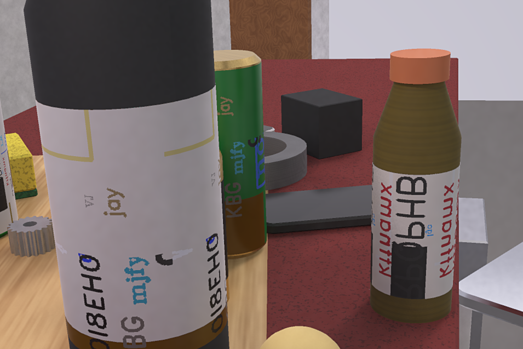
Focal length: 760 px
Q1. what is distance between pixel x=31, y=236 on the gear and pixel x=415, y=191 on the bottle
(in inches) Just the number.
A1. 10.7

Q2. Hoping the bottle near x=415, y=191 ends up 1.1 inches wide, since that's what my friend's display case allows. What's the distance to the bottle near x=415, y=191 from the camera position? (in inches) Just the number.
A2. 15.5

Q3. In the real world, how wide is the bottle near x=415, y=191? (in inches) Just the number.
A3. 1.8

